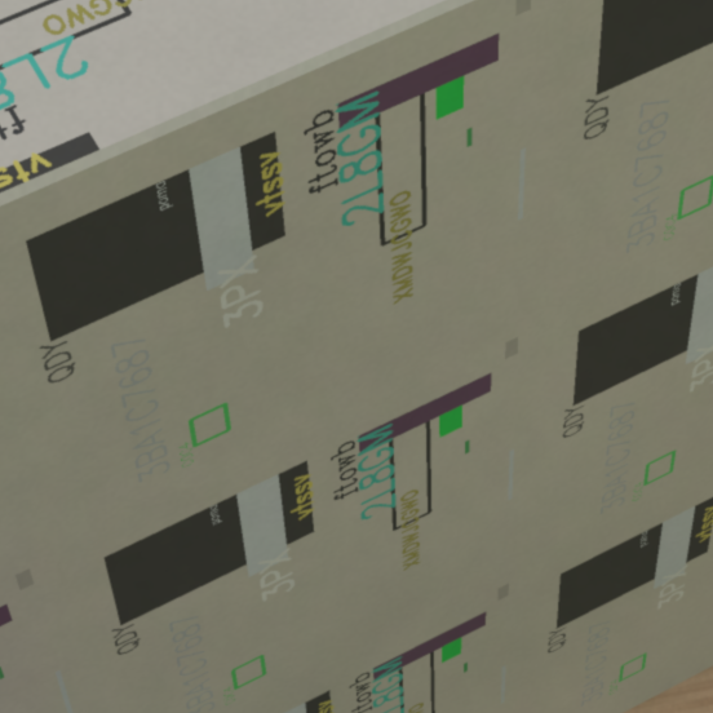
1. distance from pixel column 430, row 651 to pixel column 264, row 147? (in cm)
13.1
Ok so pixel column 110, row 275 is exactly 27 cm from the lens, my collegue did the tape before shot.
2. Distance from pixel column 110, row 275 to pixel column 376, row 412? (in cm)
6
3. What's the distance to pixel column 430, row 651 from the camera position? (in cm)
38.6
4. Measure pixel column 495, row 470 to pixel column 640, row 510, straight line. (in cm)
4.2
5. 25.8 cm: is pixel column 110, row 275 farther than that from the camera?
yes
